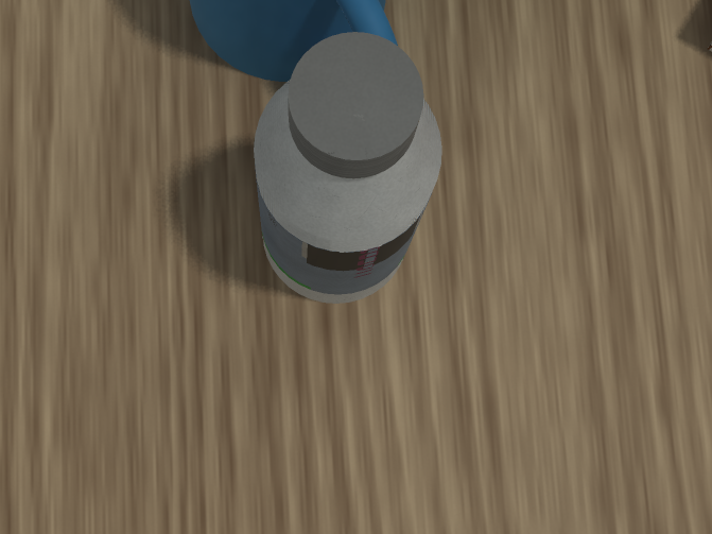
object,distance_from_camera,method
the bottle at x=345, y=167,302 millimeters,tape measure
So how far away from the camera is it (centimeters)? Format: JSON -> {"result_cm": 30.2}
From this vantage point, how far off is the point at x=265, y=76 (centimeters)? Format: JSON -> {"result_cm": 45.2}
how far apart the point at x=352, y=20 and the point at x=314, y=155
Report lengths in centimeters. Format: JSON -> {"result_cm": 8.5}
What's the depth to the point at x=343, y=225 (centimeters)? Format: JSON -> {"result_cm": 33.1}
